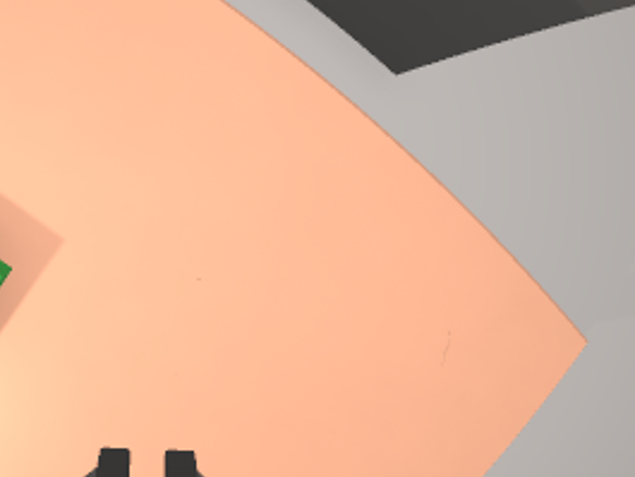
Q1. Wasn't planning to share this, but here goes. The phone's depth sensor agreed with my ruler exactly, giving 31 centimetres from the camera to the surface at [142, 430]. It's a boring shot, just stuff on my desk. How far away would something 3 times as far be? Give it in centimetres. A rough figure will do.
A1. 93 centimetres.

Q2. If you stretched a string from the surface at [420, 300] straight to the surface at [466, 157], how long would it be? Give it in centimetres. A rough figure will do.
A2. 113 centimetres.

